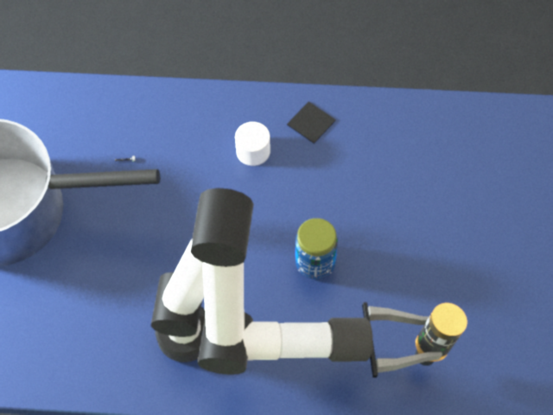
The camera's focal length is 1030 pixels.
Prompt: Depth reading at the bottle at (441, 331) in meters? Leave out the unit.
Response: 1.36

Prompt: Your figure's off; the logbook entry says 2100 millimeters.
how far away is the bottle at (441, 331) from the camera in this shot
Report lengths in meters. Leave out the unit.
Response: 2.1

